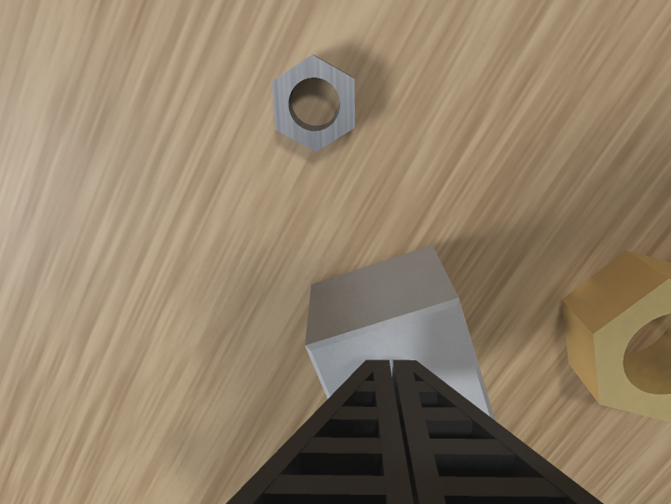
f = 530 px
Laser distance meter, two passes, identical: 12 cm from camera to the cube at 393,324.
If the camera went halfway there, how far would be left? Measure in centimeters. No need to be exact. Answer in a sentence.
It works out to 6 cm.

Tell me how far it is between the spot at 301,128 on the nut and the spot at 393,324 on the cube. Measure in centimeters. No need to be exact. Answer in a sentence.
From the spot at 301,128 on the nut to the spot at 393,324 on the cube it is 5 cm.

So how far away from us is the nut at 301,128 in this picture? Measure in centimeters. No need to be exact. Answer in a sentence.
The distance from the camera to the nut at 301,128 is 13 cm.

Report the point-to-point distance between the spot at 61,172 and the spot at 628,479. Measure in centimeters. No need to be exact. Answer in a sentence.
The 3D distance between the spot at 61,172 and the spot at 628,479 comes to 21 cm.

